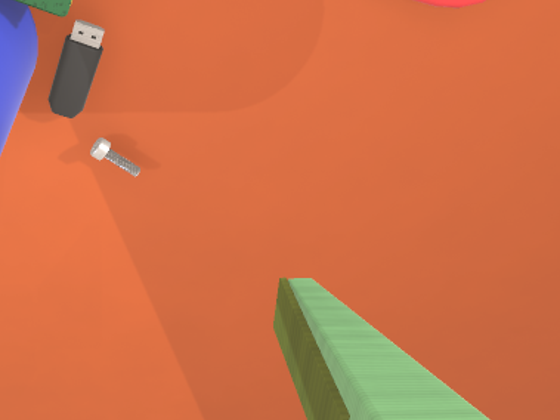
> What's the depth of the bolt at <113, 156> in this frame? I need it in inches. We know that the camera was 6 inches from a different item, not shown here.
approximately 10.8 inches
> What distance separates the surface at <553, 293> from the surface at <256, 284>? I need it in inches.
approximately 8 inches
